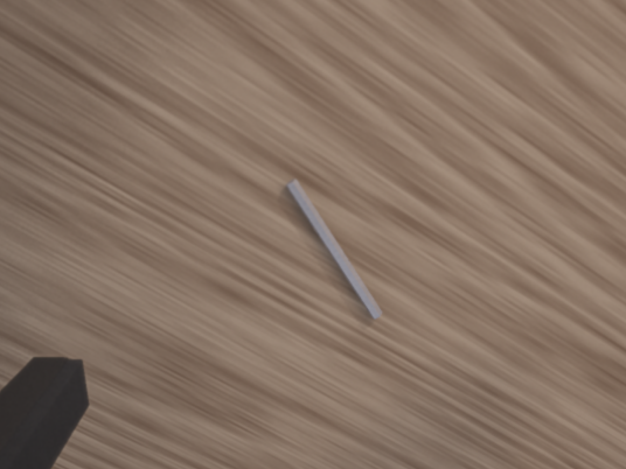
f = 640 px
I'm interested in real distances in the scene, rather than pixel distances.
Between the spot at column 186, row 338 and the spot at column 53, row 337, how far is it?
About 1.4 in, straight-line.

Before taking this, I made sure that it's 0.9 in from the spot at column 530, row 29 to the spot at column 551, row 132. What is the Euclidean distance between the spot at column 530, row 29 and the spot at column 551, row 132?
It comes to 0.9 in.

